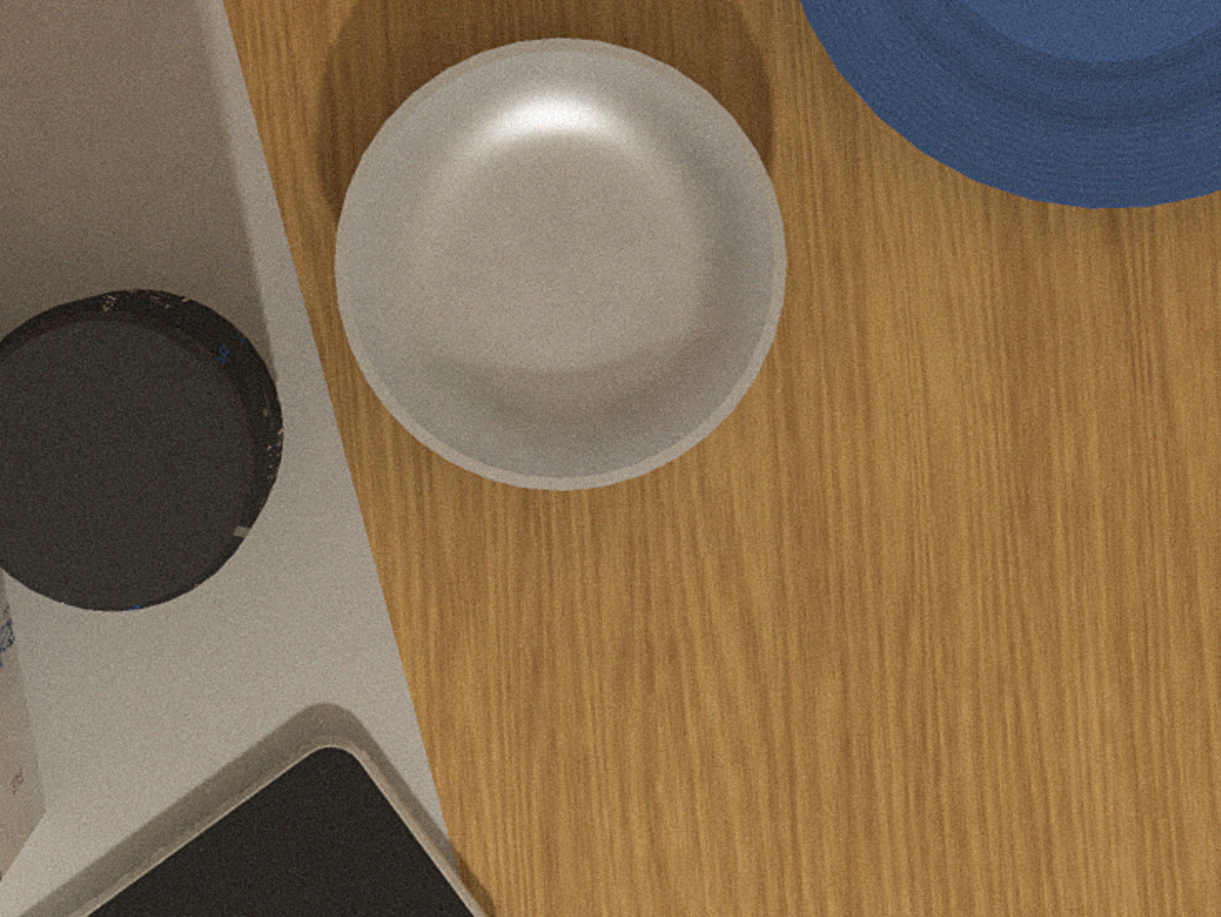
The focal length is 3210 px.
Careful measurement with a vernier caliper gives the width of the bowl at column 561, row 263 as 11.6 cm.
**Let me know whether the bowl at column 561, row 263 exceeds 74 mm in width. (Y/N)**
Y

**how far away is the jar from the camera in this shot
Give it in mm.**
755

